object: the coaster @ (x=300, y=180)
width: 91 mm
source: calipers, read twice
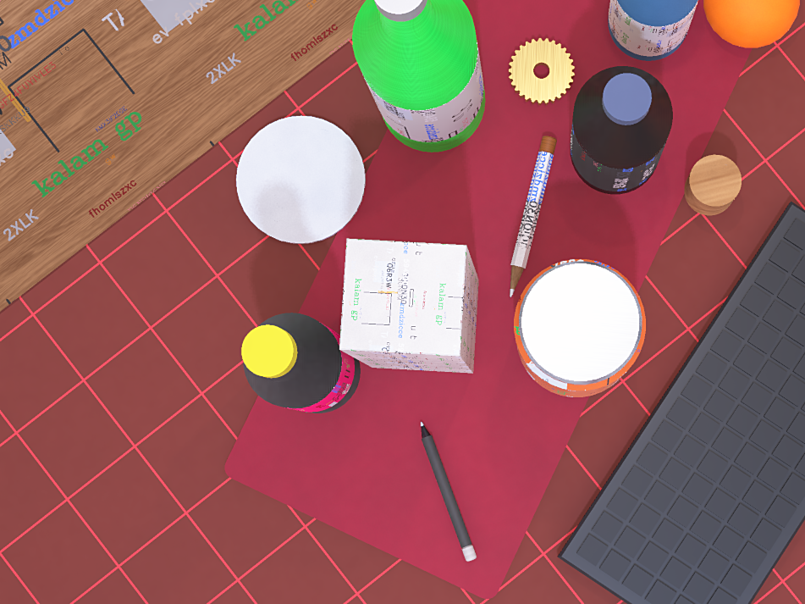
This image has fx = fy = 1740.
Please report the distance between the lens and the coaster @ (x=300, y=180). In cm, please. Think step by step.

Physical size ≈ 9.1 cm (as stated)
Edge pixels: (255, 225), (346, 134)
Size in the image = √((346 - 255)² + (225 - 134)²) = 129 px
Depth = focal length × physical size / size in the image = 1740 × 9.1 / 129 = 122.7 cm
